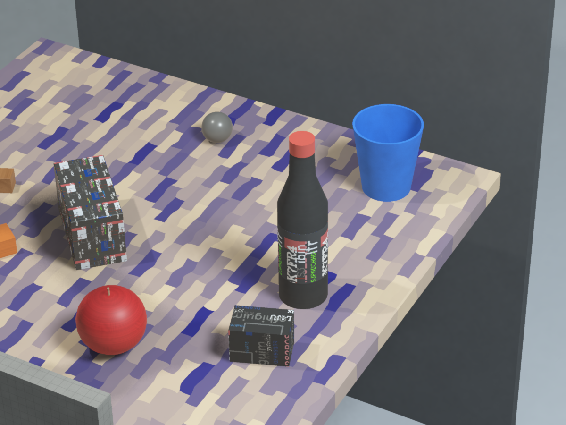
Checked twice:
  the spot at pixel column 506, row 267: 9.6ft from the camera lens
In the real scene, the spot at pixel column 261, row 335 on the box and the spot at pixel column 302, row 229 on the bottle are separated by 0.5ft, point to point.
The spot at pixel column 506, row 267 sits 9.6ft from the camera.
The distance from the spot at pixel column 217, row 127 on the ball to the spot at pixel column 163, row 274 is 1.1ft.
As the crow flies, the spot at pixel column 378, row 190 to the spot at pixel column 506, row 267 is 1.4ft.
